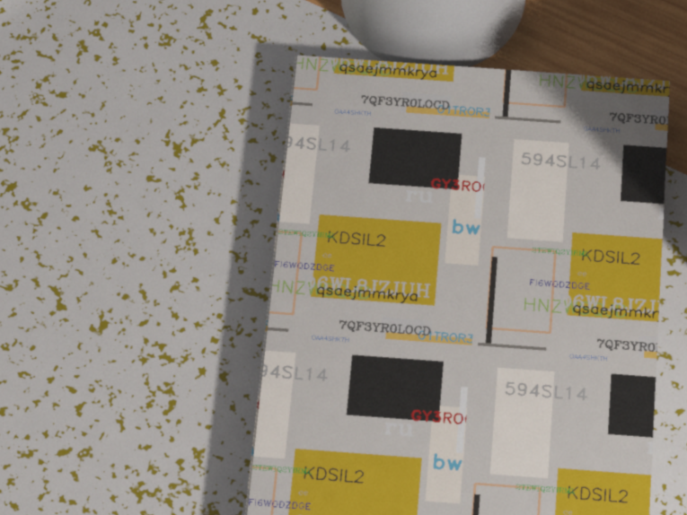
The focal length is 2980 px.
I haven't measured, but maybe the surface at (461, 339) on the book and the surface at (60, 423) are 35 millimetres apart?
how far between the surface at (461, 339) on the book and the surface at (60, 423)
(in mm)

about 162 millimetres

